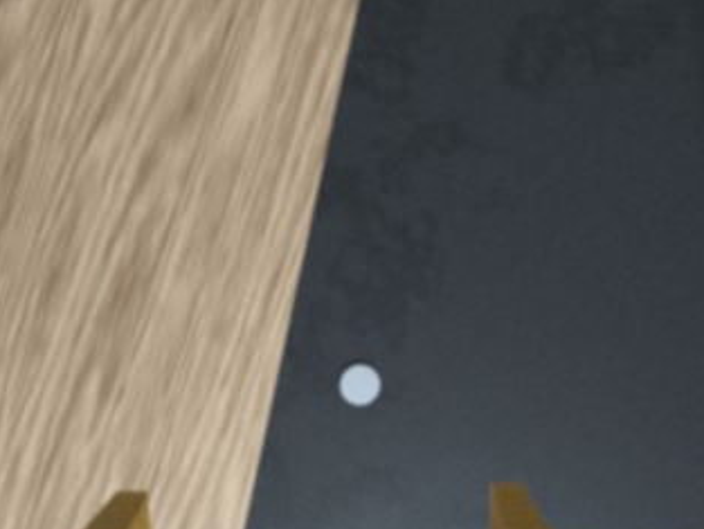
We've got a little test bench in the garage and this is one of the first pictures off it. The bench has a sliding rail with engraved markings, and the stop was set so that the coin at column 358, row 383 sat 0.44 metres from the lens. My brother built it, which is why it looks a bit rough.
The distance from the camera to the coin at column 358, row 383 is 0.44 metres.
